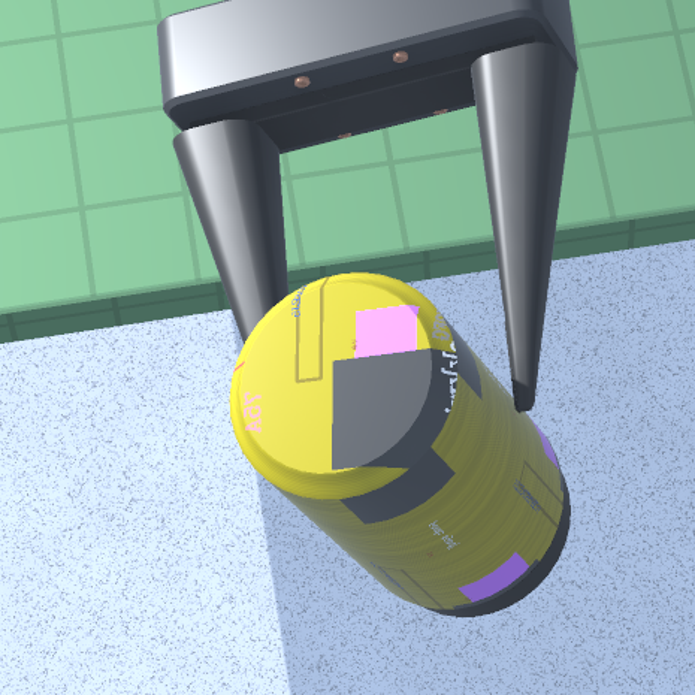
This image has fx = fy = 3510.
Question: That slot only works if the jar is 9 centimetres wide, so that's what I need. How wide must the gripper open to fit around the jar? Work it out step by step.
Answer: Distance from the camera ≈ 106.8 cm
Edges: (322, 530), (486, 366)
Apparent span = √((486 - 322)² + (530 - 366)²) = 232 px
Real span = distance from the camera · apparent span / focal length = 106.8 · 232 / 3510 = 7.1 cm
